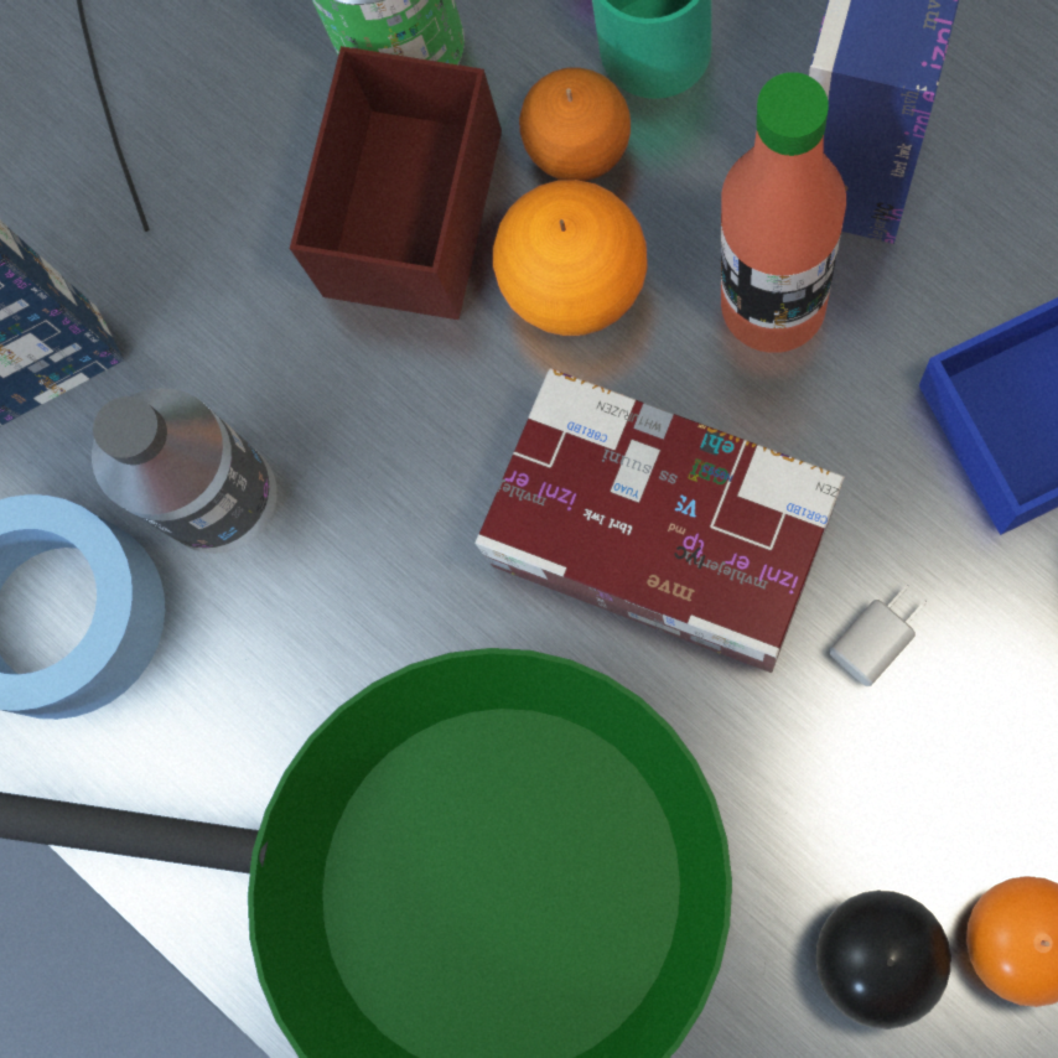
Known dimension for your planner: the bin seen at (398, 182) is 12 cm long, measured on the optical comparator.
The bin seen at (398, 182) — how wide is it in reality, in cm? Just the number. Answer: 8.4
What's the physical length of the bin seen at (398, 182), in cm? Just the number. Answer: 12
